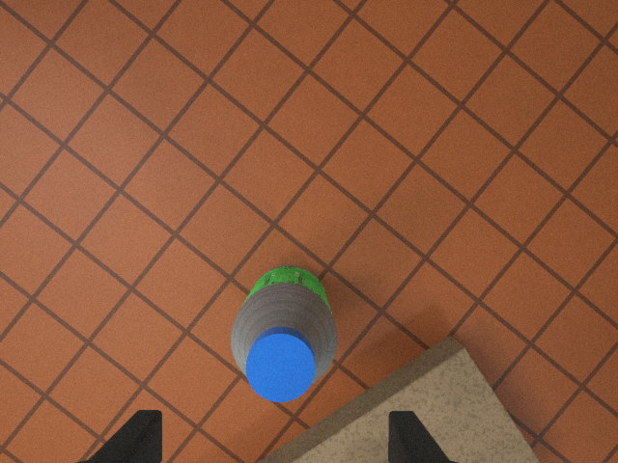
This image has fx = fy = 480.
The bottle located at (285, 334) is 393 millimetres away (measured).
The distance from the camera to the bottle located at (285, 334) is 393 millimetres.
